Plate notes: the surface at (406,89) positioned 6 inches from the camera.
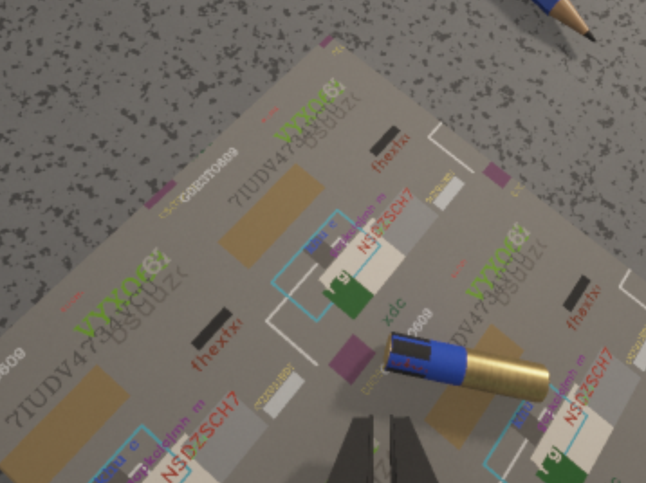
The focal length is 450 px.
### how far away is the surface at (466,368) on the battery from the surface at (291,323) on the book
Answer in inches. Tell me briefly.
It comes to 1.8 inches.

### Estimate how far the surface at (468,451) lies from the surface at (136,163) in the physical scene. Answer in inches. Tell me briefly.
It comes to 4.9 inches.

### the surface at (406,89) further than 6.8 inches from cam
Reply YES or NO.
NO

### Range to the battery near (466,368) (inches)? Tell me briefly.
4.2 inches.

